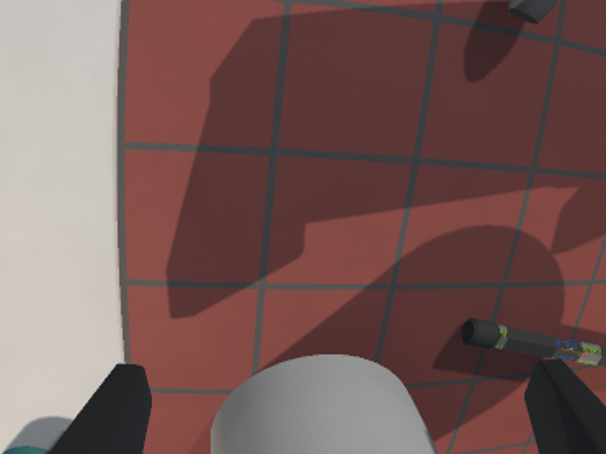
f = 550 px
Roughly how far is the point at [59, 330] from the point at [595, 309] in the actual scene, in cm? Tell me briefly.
Estimated: 18.8 centimetres.
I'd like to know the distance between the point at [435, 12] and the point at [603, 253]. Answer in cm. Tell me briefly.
My estimate is 10.8 centimetres.
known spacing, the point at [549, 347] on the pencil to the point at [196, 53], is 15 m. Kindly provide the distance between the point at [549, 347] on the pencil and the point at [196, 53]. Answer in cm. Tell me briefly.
That 15 m doesn't fit this picture. I'd estimate 15 centimetres.
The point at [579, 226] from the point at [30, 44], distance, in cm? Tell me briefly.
That's roughly 17.5 centimetres.
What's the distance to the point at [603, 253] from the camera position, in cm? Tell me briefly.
About 17.6 centimetres.
